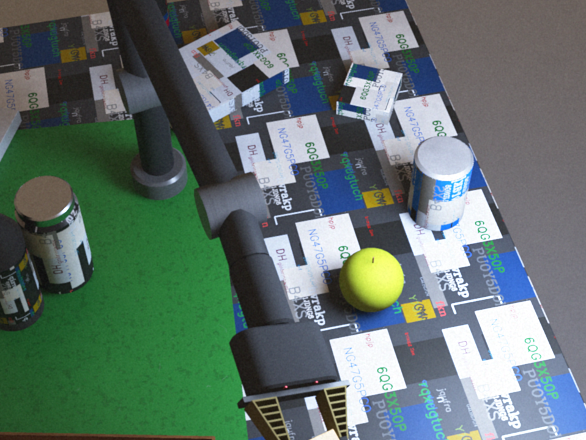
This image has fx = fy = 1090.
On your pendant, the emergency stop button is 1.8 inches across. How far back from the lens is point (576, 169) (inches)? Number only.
99.9

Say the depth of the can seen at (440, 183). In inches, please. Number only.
52.8

